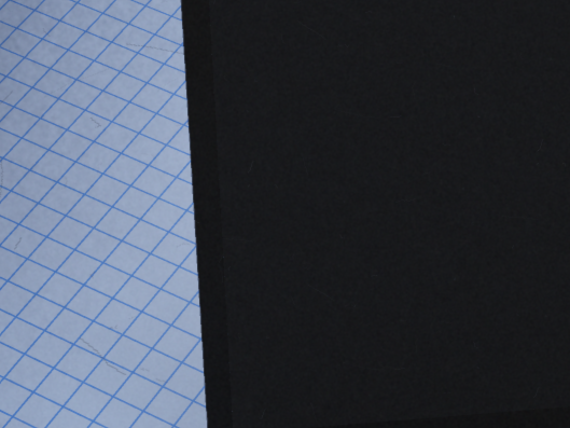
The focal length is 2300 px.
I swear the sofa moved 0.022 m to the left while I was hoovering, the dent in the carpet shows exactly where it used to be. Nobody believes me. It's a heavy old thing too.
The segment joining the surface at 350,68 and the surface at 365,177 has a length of 0.041 m.
